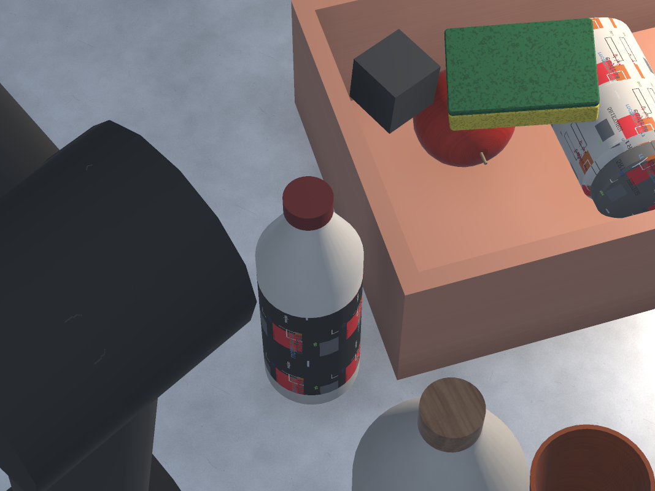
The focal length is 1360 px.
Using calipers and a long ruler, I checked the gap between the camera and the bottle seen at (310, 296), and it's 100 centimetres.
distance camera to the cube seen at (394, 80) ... 115.9 centimetres
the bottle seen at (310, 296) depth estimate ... 100 centimetres
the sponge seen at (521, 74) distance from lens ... 116.3 centimetres
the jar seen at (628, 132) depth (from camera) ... 117.2 centimetres
